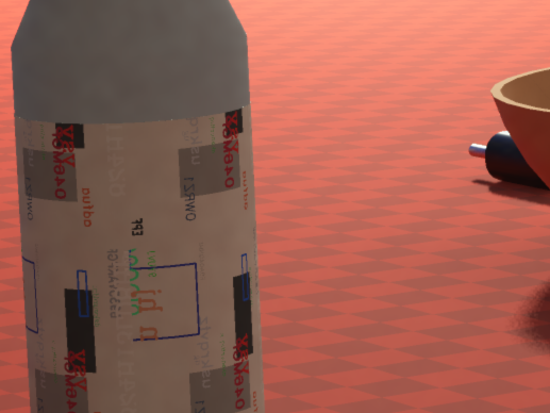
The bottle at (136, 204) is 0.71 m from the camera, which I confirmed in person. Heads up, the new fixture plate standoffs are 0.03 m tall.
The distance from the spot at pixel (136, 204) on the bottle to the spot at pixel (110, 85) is 0.02 m.
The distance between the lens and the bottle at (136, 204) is 0.71 m.
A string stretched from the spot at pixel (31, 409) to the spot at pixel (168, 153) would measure 0.06 m.
